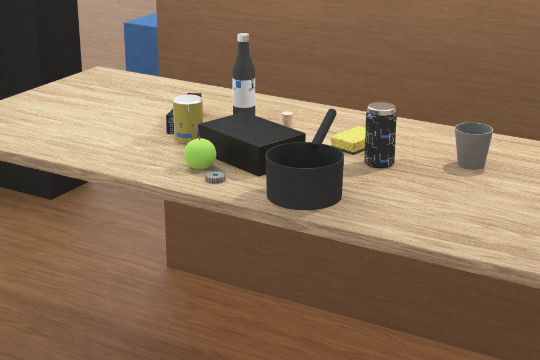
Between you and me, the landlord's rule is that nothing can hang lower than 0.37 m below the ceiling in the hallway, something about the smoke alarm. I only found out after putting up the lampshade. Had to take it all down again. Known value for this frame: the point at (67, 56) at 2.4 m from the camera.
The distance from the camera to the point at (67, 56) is 2.4 m.
